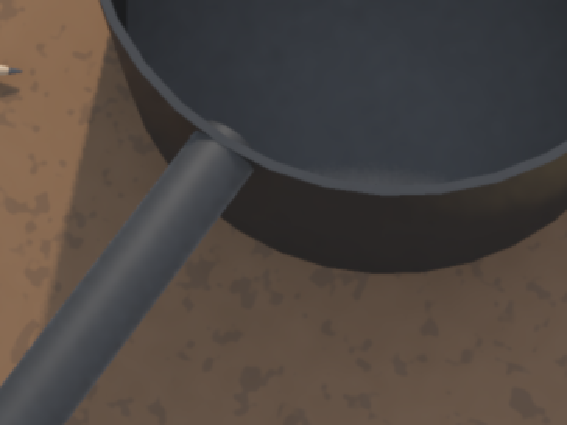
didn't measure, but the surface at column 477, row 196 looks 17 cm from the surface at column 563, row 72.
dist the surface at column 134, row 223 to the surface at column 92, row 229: 13 cm
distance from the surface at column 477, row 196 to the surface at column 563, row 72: 13 cm
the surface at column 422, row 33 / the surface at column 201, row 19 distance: 8 cm
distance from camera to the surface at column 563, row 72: 81 cm
